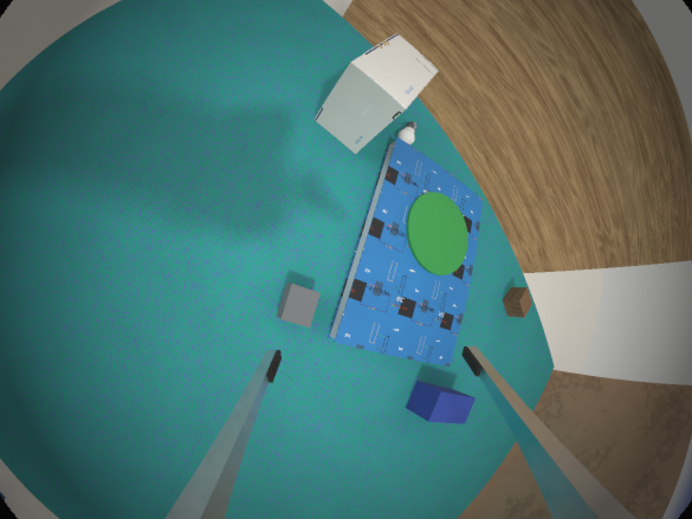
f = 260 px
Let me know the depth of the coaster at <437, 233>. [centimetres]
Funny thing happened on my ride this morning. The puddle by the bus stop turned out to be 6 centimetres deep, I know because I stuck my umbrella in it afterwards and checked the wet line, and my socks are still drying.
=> 26
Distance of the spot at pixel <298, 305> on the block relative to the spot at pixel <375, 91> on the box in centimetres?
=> 17.6
